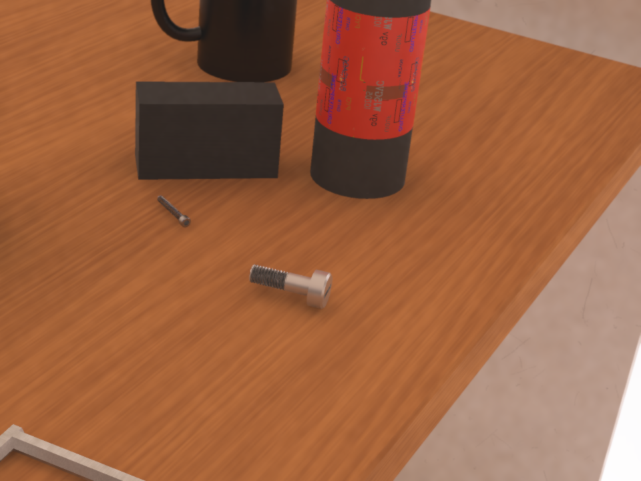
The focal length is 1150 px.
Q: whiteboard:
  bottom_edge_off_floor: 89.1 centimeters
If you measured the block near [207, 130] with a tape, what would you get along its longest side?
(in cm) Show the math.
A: Depth ≈ 68.4 cm
Edges: (135, 130), (281, 130)
Size in the image = 281 - 135 = 146 px
Physical size = depth × size in the image / focal length = 68.4 × 146 / 1150 = 8.7 cm
